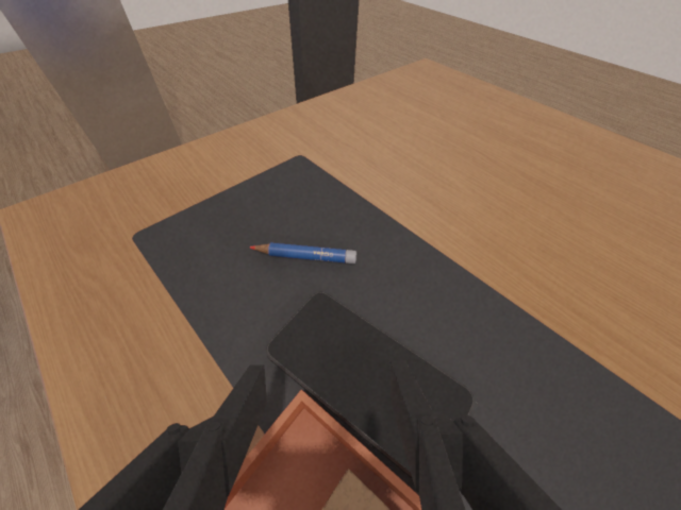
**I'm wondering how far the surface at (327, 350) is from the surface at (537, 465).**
About 16.1 cm.

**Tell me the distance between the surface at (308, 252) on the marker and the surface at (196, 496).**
About 21.8 cm.

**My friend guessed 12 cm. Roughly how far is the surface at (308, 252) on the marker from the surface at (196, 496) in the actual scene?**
About 21.8 cm.

